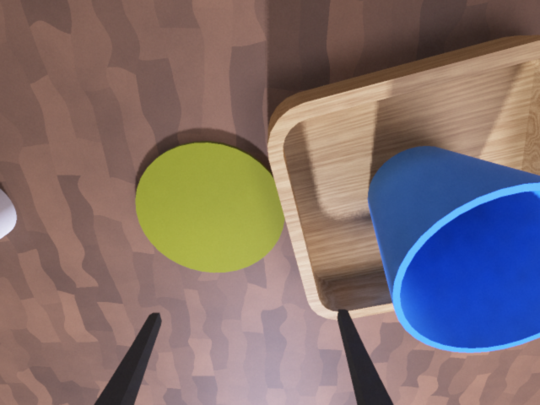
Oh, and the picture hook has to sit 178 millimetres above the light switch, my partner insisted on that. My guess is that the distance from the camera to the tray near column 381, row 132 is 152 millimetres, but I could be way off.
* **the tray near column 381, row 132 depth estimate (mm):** 181
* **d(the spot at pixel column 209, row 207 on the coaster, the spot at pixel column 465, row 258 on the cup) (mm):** 159
